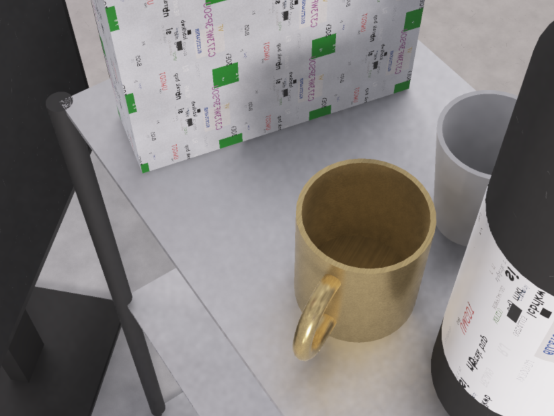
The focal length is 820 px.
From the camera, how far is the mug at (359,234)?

Maybe 0.509 m.

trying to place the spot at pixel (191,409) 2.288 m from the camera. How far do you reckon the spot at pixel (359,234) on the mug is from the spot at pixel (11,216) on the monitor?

I get 0.529 m.

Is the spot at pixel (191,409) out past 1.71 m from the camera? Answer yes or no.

No

